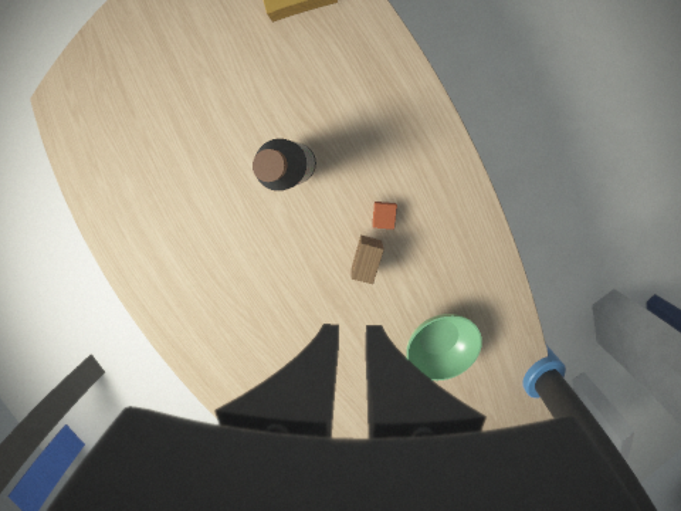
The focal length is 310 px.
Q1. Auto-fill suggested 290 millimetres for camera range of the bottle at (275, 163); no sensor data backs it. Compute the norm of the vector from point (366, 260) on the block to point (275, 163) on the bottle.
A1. roughly 169 millimetres

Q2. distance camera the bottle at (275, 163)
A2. roughly 268 millimetres

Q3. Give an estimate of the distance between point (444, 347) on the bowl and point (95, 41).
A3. roughly 795 millimetres

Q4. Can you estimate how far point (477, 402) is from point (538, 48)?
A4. roughly 1177 millimetres

